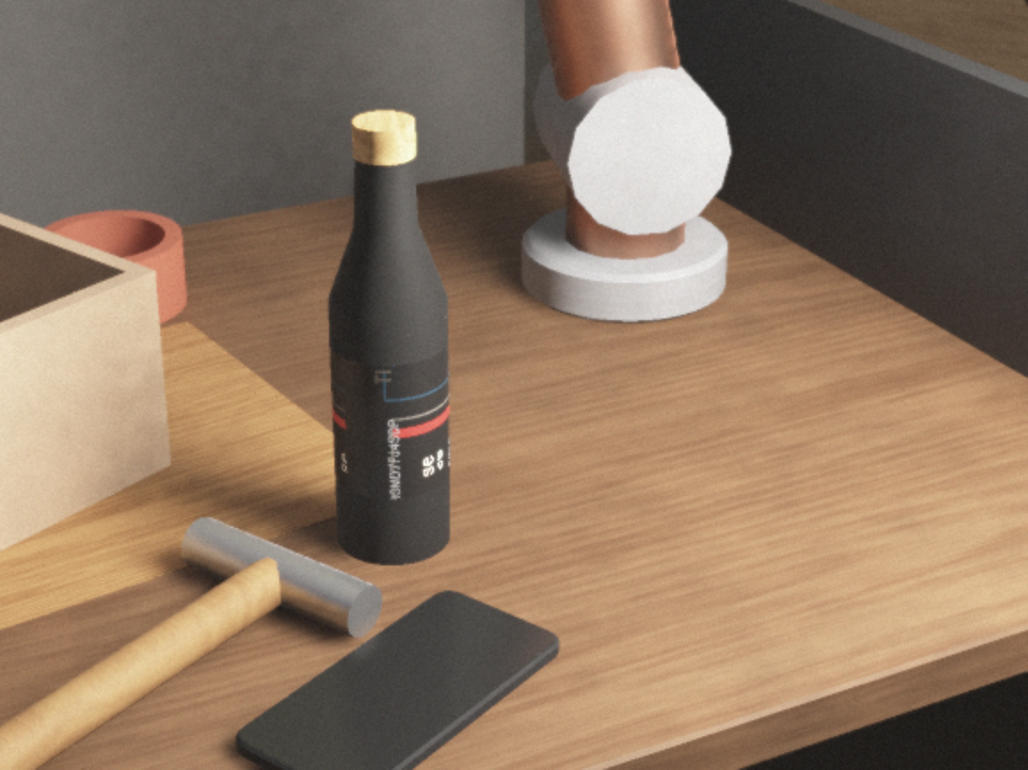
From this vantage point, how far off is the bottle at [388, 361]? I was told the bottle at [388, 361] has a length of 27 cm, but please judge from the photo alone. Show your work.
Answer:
True span ≈ 23.5 cm
Endpoints: (384, 111), (392, 564)
Span in the image = √((392 - 384)² + (564 - 111)²) = 453 px
Focal length ≈ 1900 px
Distance from the camera = focal length × true span / span in the image = 1900 × 23.5 / 453 = 98.6 cm
